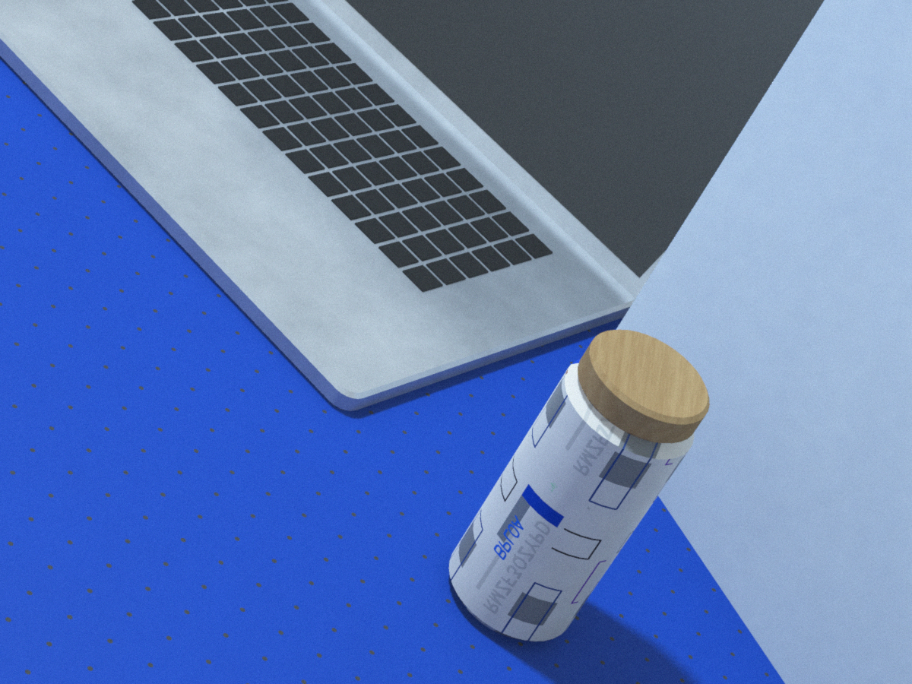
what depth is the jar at 944mm.
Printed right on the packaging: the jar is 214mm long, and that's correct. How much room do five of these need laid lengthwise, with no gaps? 1070mm.
